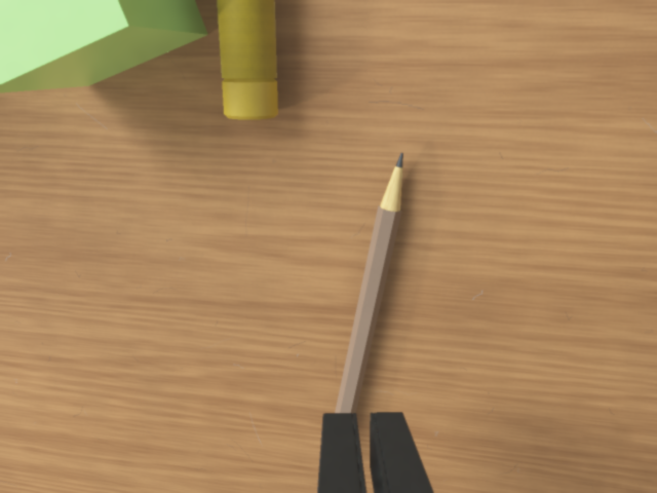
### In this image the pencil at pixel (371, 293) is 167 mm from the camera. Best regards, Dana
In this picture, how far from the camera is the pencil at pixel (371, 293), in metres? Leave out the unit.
0.167

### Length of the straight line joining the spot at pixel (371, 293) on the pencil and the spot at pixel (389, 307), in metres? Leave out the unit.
0.012

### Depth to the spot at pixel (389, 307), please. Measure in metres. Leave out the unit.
0.175

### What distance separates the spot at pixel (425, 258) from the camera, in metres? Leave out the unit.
0.167

